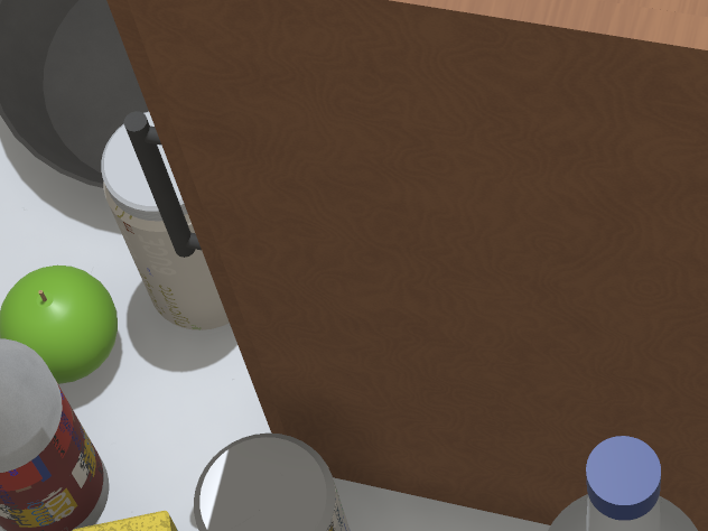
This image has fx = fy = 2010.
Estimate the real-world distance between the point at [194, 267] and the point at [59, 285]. Estimated: 8.6 cm.
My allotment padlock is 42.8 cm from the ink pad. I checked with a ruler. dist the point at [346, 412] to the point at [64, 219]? Approximately 28.5 cm.
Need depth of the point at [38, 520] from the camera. The depth is 111.9 cm.
